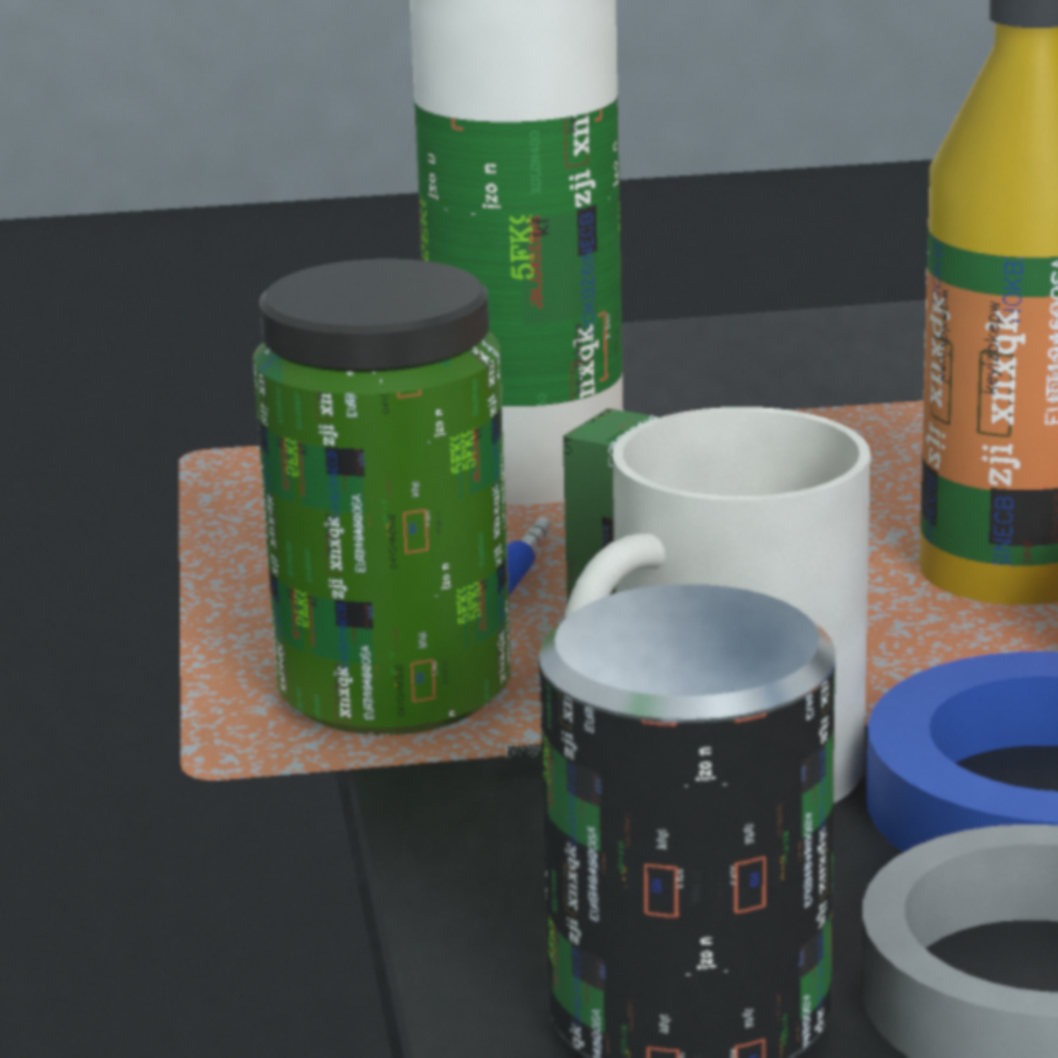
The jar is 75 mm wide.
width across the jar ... 75 mm
